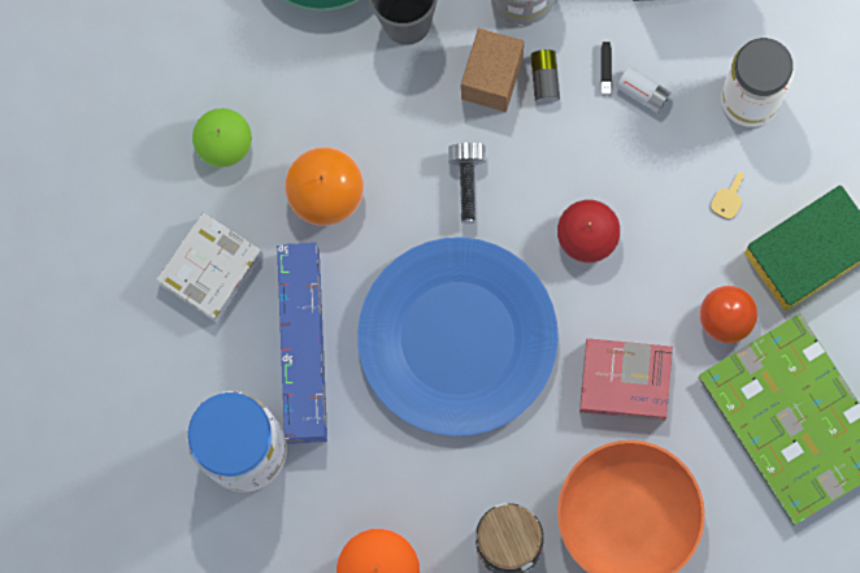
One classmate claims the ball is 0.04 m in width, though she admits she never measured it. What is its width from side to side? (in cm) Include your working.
Distance from the camera ≈ 239.1 cm
Edge pixels: (699, 314), (756, 314)
Size in the image = 756 - 699 = 57 px
Focal length ≈ 2450 px
Physical size = distance from the camera × size in the image / focal length = 239.1 × 57 / 2450 = 5.6 cm
